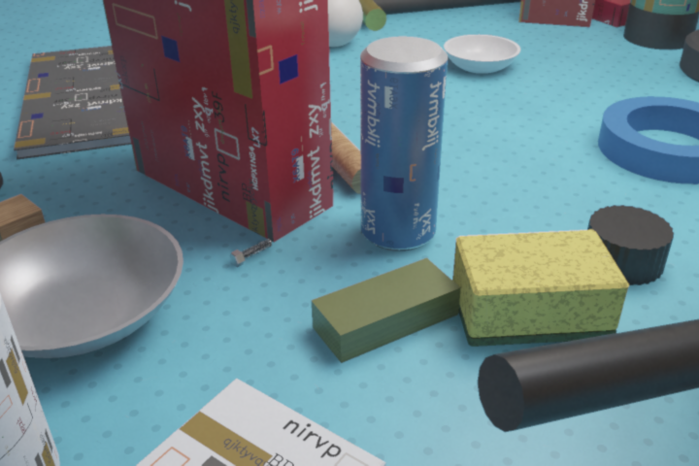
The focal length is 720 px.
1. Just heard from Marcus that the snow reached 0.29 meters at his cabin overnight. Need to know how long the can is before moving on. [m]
0.138 meters
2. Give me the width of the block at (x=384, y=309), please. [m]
0.04 meters
